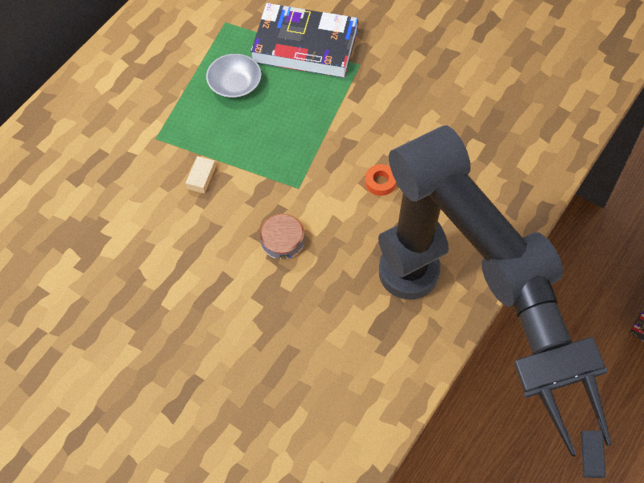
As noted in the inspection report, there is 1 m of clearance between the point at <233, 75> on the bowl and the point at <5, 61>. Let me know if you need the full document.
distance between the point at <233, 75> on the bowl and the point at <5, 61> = 1 m.
